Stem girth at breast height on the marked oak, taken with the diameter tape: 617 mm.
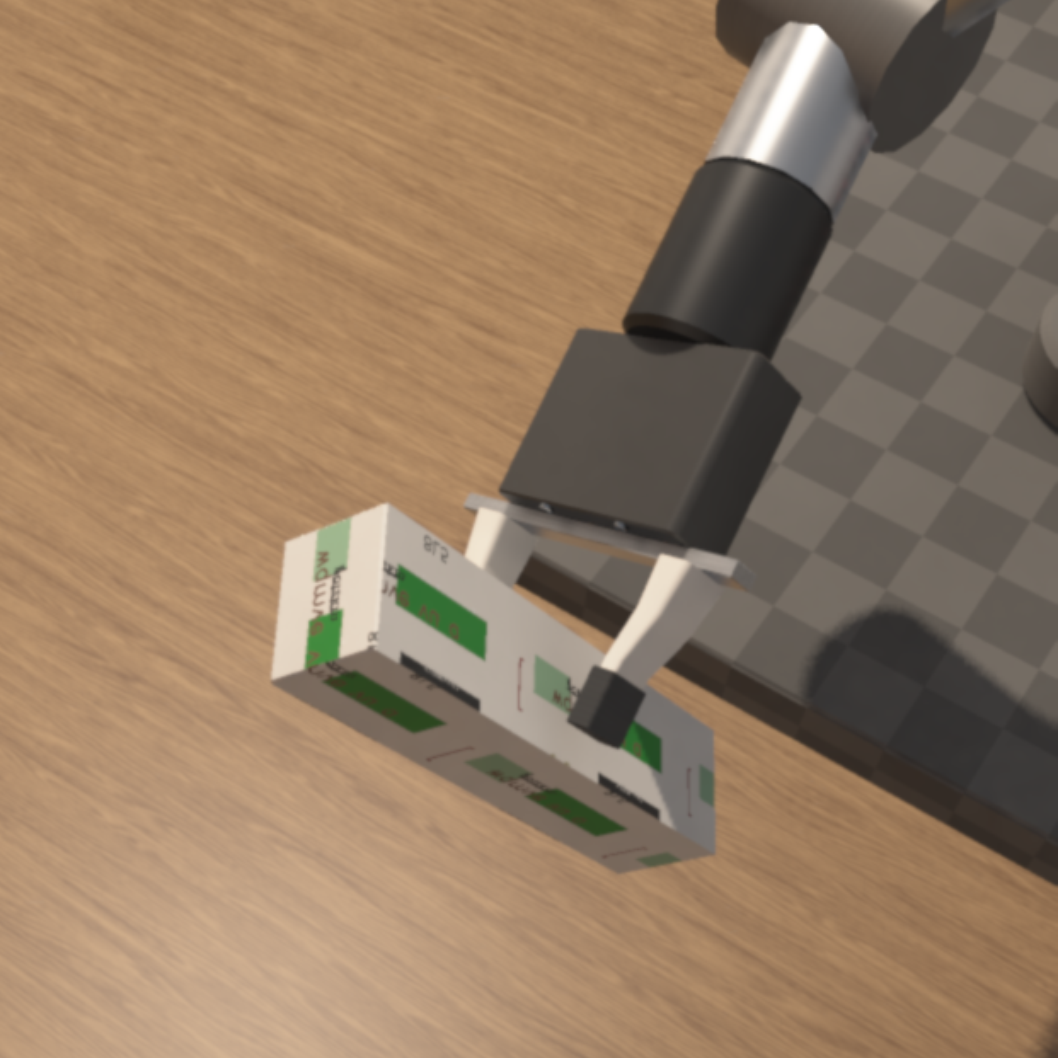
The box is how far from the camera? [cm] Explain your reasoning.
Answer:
Real span ≈ 6.1 cm
Edges: (454, 782), (546, 615)
Span in the image = √((546 − 454)² + (782 − 615)²) = 191 px
Focal length ≈ 1730 px
Depth = focal length × real span ÷ span in the image = 1730 × 6.1 ÷ 191 = 55.3 cm
